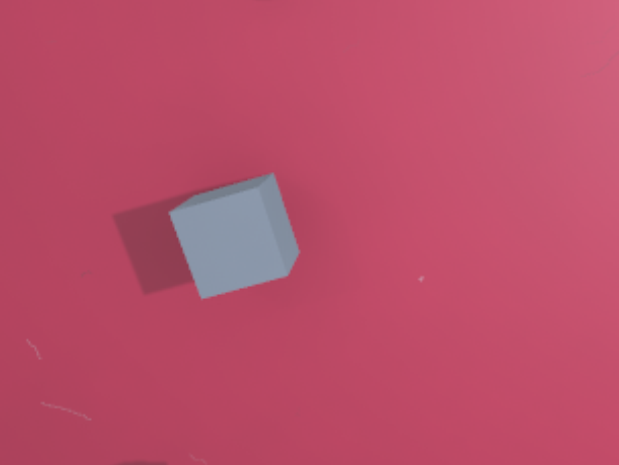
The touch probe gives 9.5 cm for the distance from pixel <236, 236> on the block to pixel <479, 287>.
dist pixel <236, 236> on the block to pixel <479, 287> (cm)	9.5
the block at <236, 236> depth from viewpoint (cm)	25.3
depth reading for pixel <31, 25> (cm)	27.8
